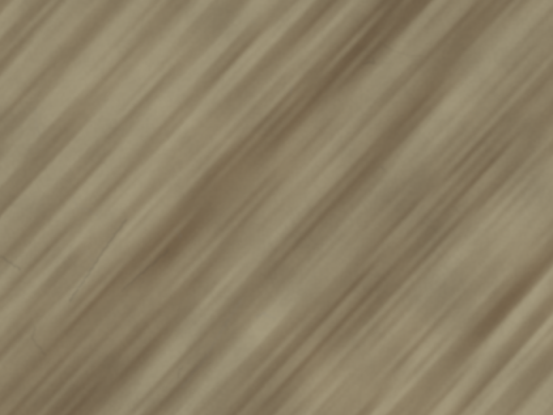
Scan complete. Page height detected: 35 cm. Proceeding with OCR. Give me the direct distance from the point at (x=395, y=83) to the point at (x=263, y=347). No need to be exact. 9 cm
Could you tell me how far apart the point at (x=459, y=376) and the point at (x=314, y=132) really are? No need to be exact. 9 cm
